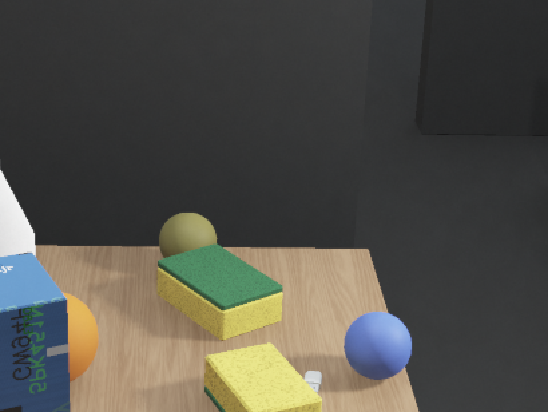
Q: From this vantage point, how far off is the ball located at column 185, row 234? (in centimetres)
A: 123
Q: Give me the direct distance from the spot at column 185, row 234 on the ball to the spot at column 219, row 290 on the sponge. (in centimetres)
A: 10
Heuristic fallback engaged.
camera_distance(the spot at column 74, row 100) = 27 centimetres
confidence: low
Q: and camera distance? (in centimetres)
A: 141
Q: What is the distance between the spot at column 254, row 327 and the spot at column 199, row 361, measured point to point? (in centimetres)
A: 7
